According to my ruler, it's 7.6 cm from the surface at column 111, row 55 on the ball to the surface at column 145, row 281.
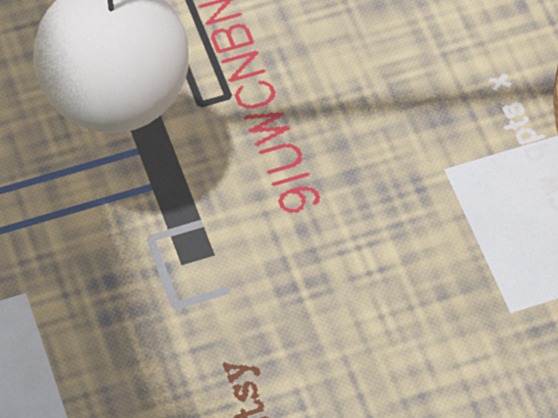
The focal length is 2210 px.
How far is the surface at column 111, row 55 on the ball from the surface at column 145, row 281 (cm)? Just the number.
7.6
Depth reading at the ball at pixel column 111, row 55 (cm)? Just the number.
54.4
